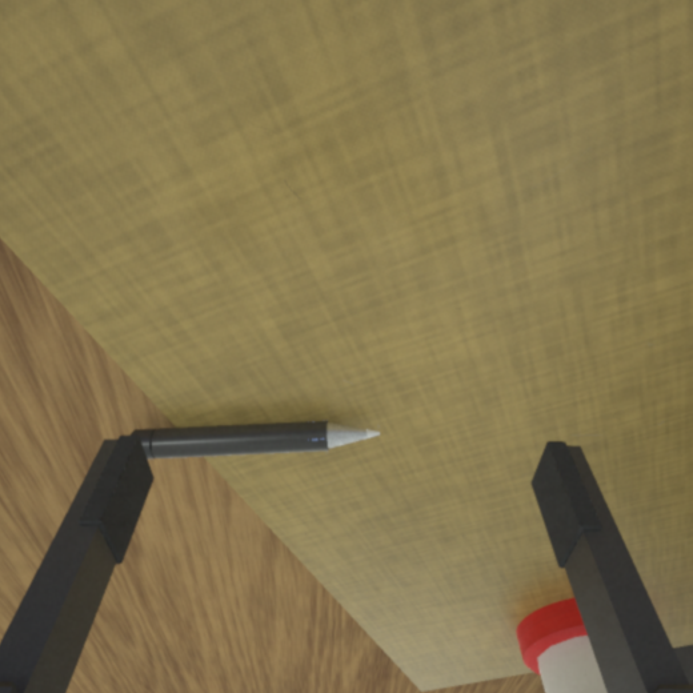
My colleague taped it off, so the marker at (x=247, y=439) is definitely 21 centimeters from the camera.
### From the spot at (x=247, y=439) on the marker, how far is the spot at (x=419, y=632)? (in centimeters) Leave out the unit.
23.8

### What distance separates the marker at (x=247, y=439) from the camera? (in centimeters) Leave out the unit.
21

